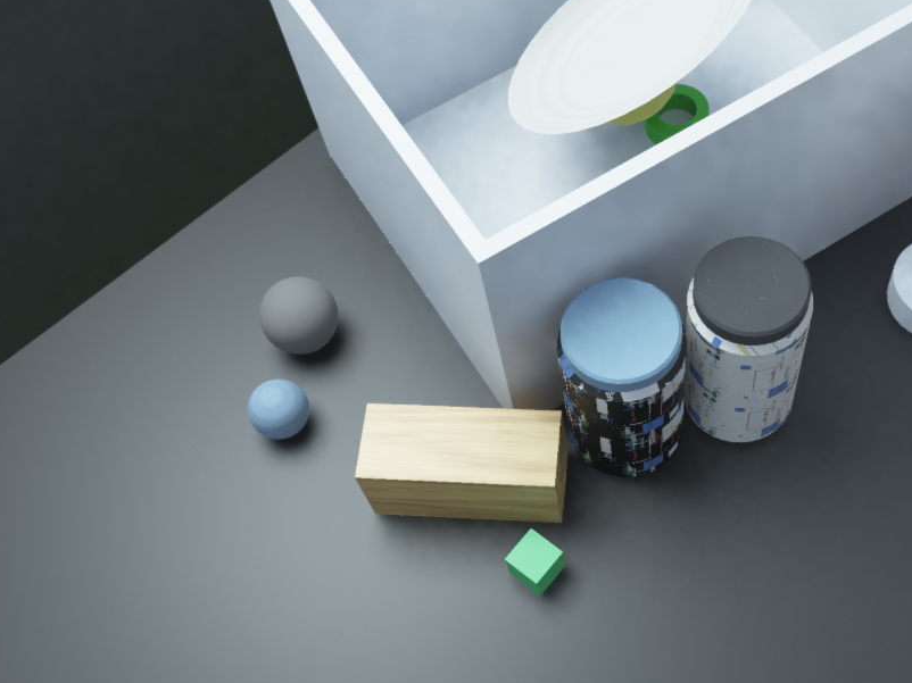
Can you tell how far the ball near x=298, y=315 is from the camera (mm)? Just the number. 866
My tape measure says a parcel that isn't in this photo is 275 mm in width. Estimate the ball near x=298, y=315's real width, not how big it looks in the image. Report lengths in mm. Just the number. 55
